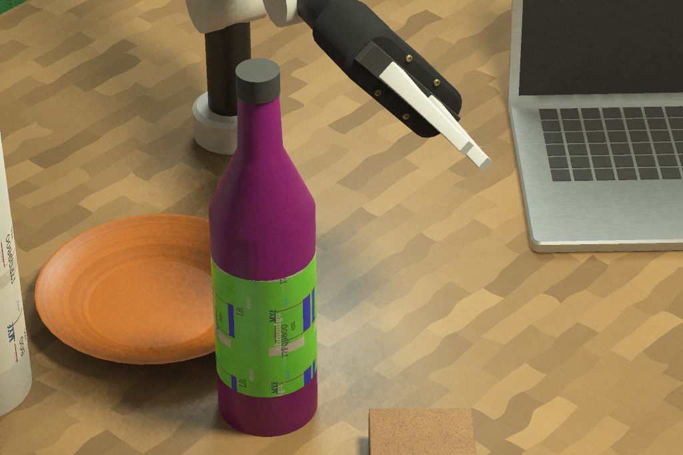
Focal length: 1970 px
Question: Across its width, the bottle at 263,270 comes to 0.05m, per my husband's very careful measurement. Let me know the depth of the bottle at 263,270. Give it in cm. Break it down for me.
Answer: Actual size = 5.0 cm (as stated)
Edges: (210, 248), (315, 246)
Size in pixels = √((315 − 210)² + (248 − 246)²) = 105 px
Depth = focal length × actual size / size in pixels = 1970 × 5.0 / 105 = 93.8 cm
